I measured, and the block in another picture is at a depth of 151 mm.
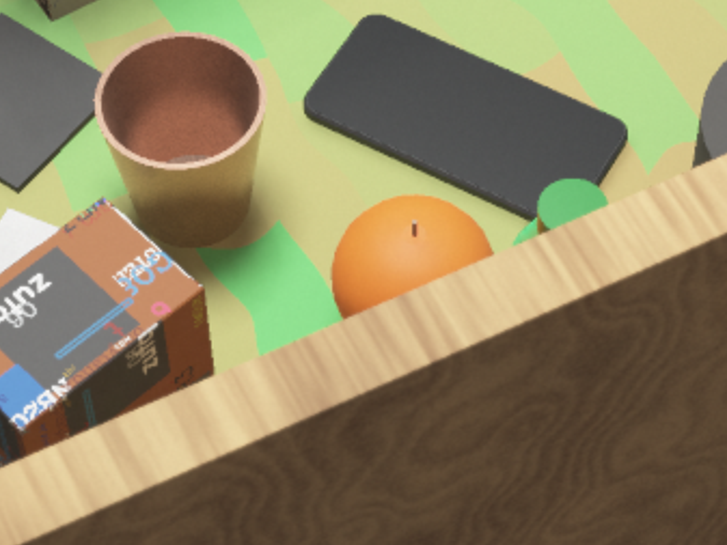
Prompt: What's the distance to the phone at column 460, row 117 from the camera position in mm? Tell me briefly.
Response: Approximately 1253 mm.

